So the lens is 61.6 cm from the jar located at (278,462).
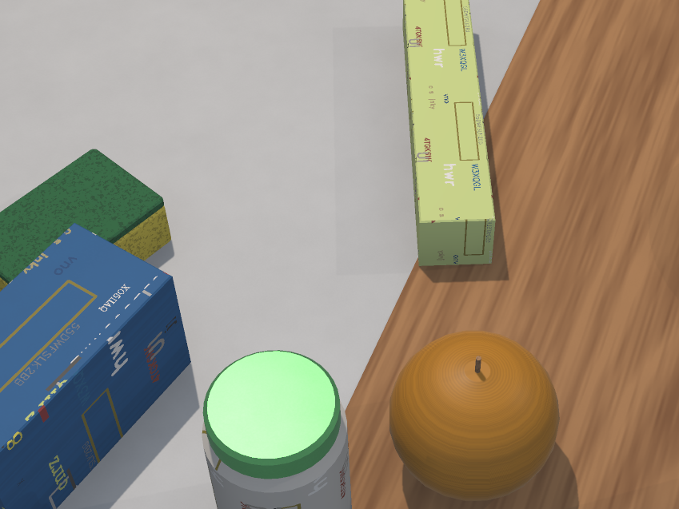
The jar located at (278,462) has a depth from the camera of 61.6 cm.
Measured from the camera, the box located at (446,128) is 86.5 cm away.
